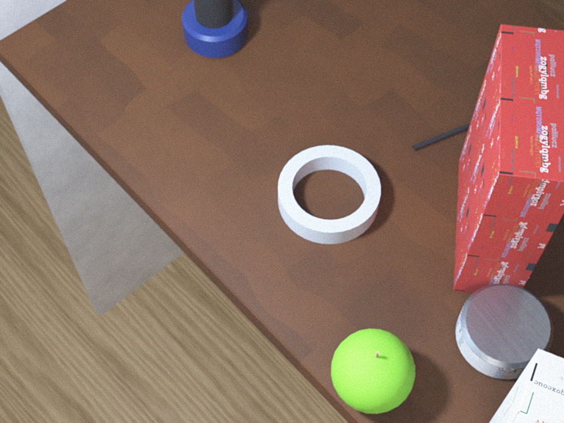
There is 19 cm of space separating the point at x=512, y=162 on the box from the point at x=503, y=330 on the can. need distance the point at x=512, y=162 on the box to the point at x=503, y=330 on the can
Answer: It comes to 19 cm.
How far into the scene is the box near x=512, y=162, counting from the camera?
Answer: 69.6 cm from the camera.
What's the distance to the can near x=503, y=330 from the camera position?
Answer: That's 81.4 cm.
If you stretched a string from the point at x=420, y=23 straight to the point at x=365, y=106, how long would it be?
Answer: It comes to 14.1 cm.
